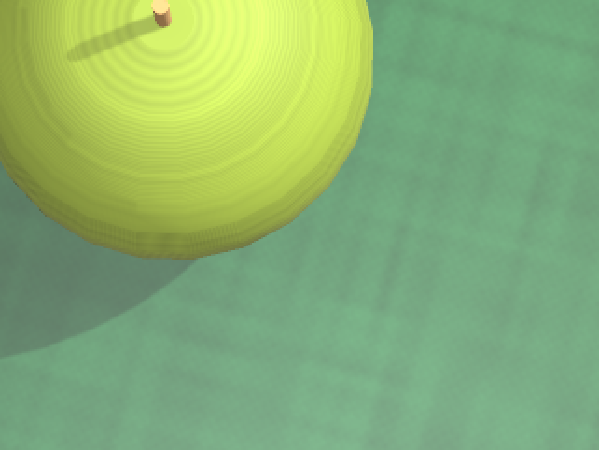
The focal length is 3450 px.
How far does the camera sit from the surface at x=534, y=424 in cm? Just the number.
57.9
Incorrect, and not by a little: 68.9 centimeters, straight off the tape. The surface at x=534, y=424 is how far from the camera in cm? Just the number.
68.9
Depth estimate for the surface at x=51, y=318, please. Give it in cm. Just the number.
69.3
